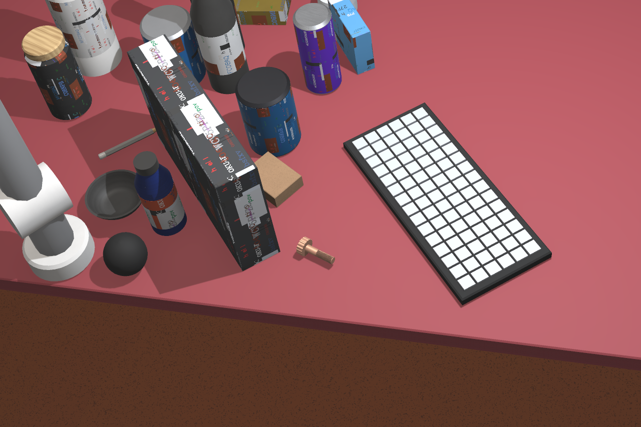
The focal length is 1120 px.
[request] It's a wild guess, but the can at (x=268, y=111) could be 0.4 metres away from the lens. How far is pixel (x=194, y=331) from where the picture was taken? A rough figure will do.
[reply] Approximately 2.3 metres.
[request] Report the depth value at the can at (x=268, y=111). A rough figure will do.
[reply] I'd say 1.5 metres.
